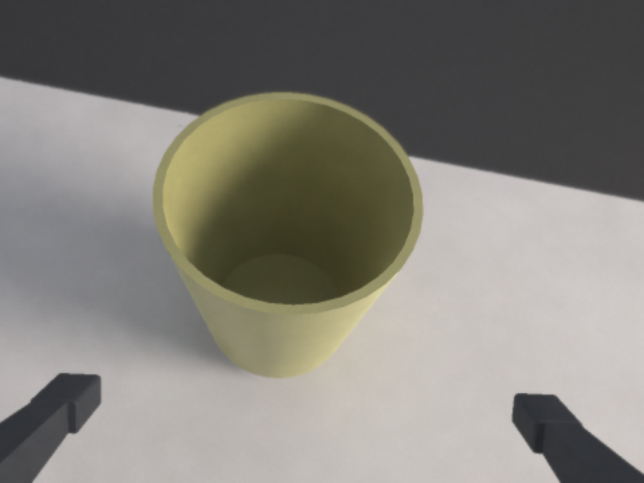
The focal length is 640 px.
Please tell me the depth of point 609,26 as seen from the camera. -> Close to 53.2 inches.
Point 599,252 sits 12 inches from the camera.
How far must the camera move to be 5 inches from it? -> That would be 7 inches.
